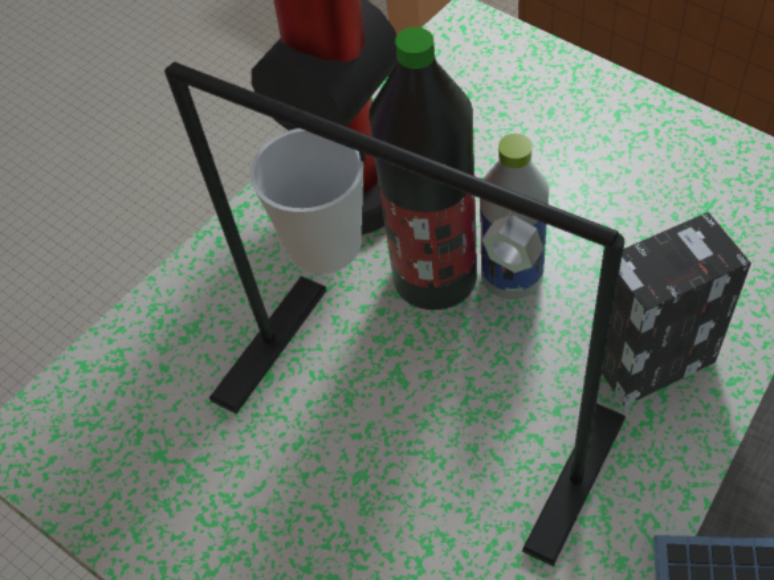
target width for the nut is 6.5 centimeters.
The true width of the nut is 3.5 centimeters.
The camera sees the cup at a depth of 70.8 centimeters.
